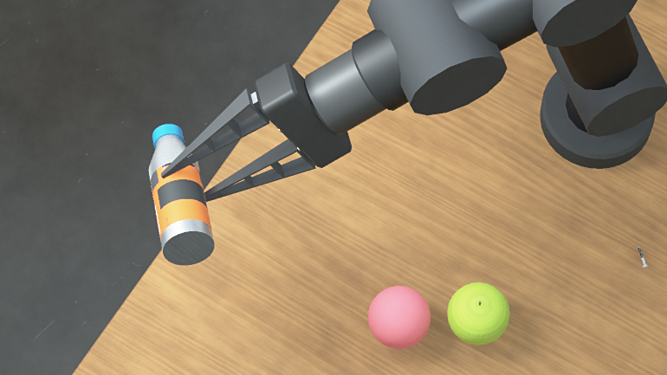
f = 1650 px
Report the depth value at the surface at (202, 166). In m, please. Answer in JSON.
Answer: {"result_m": 2.87}
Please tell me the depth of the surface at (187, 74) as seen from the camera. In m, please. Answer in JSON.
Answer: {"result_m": 2.94}
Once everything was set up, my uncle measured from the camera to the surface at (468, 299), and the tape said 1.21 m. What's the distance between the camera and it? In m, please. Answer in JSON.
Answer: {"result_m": 1.21}
